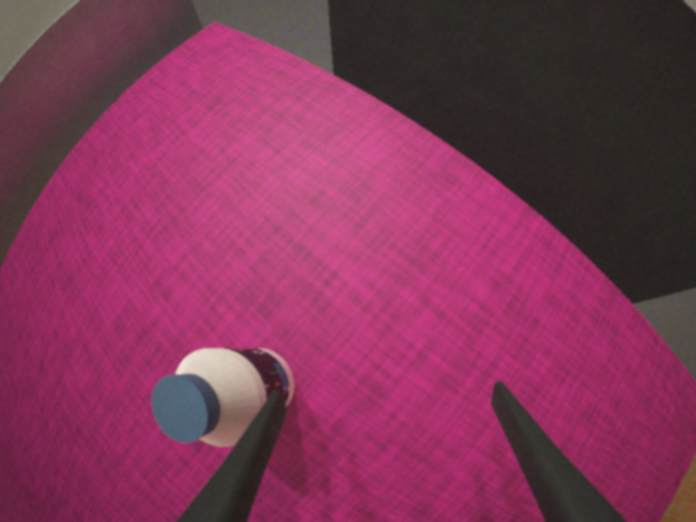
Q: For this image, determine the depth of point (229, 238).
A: roughly 251 millimetres
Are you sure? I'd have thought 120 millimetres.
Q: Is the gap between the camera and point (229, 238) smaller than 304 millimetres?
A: yes
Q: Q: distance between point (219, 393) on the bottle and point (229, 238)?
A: roughly 153 millimetres
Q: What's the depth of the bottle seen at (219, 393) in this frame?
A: roughly 125 millimetres
